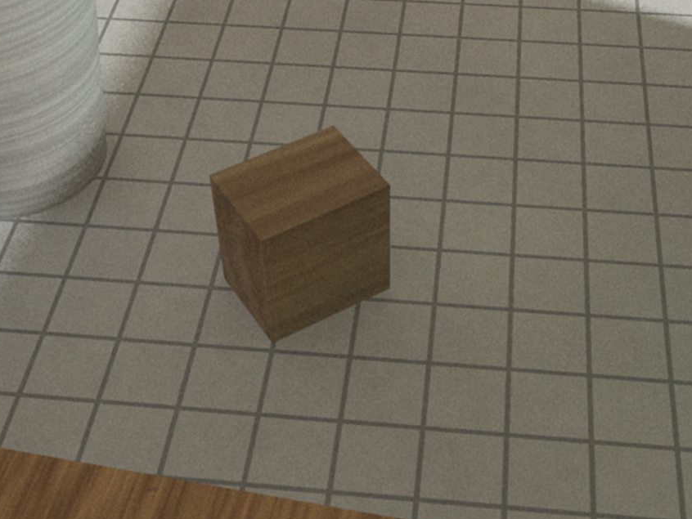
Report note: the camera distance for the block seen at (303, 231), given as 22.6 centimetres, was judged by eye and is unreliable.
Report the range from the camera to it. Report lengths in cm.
The depth is 26.9 cm.
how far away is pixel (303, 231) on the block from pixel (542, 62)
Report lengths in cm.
Somewhere around 13.1 cm.
